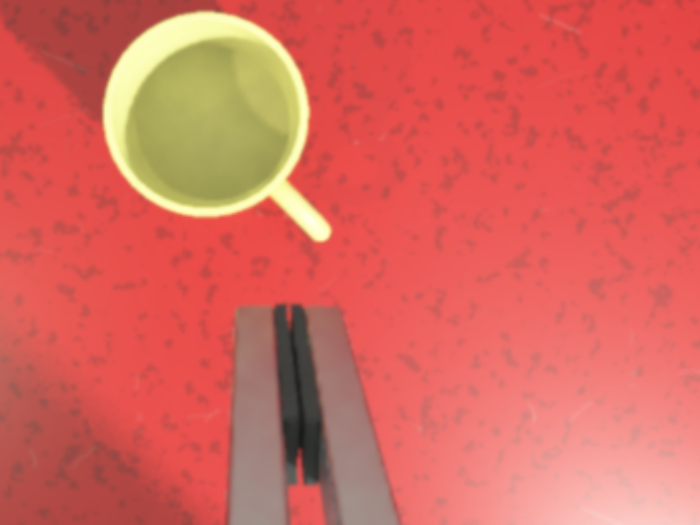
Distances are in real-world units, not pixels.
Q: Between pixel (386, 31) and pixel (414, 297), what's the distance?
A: Roughly 5.9 inches
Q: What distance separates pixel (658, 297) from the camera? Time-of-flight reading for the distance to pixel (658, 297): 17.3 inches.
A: 17.3 inches
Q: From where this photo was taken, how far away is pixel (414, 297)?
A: Roughly 16.5 inches
